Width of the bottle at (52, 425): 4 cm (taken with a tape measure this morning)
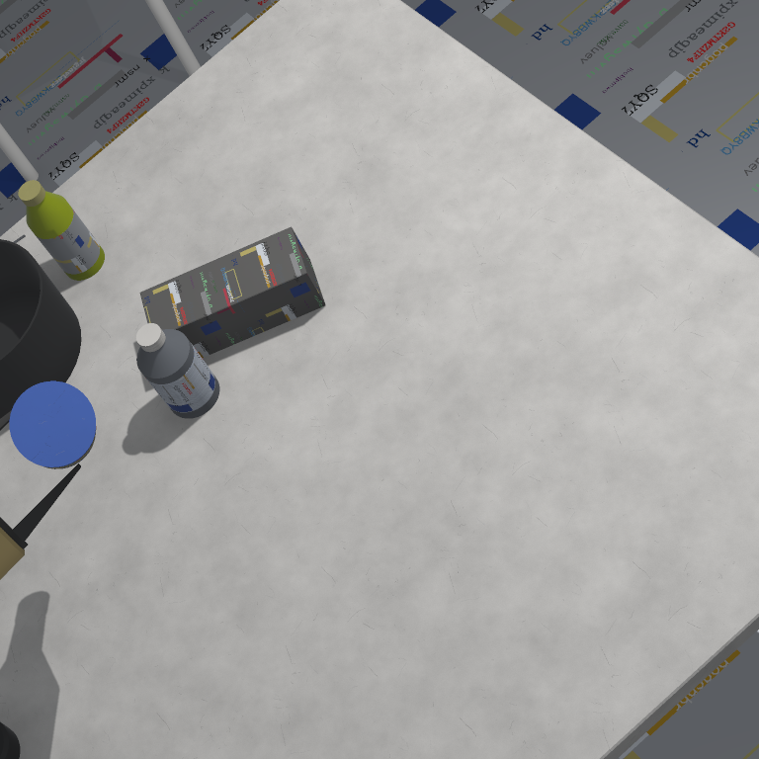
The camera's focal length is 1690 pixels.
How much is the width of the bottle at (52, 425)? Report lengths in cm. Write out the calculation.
Real span ≈ 4.0 cm (given)
So the width is 4.0 cm.
